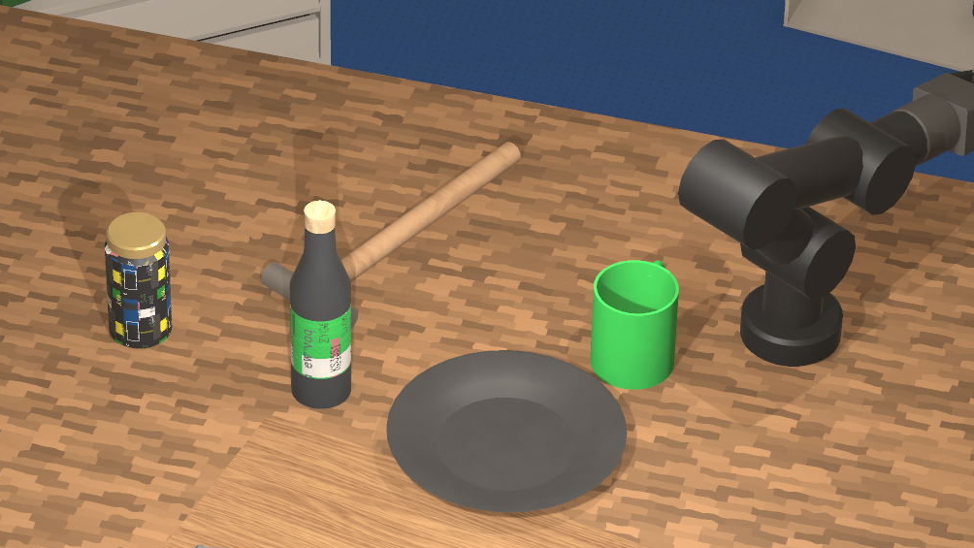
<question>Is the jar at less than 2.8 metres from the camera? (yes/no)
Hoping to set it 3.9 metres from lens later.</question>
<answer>no</answer>
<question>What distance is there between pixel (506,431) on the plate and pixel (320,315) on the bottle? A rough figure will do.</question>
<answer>0.2 metres</answer>
